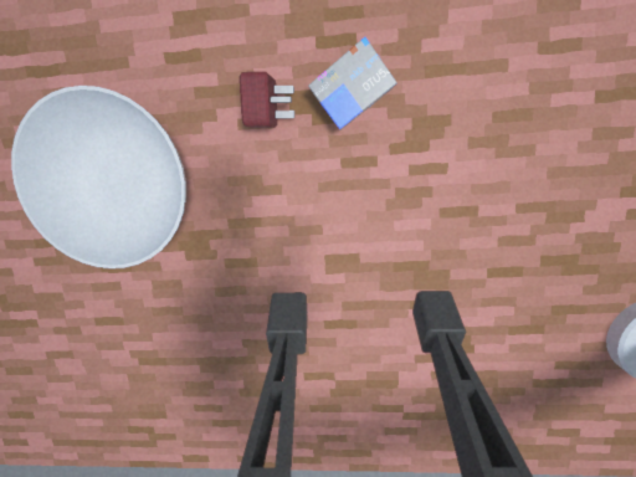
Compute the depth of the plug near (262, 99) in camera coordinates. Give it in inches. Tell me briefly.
12 inches, roughly.
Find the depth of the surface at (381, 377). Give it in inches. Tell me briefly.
Around 16.2 inches.
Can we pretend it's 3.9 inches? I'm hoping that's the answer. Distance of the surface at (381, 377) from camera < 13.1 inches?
no
